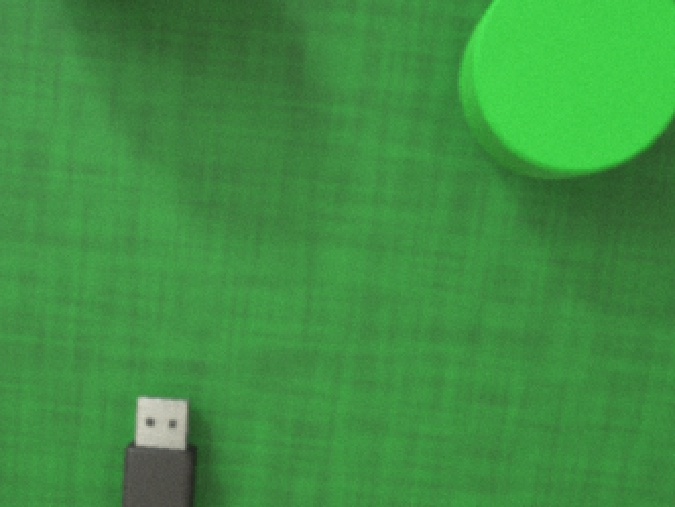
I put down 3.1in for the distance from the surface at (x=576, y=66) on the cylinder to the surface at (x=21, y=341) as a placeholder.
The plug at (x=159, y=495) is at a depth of 7.6in.
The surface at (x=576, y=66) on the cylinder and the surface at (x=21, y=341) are 5.6in apart.
